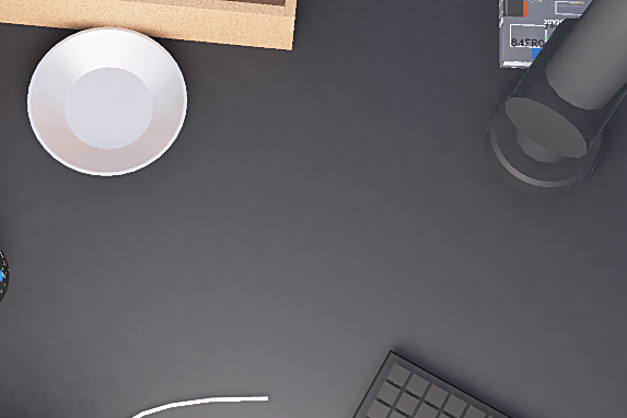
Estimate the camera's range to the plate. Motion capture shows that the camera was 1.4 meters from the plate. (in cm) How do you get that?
Distance from the camera = 140.0 cm (given)
No estimate is needed, so the answer is 140.0 cm.
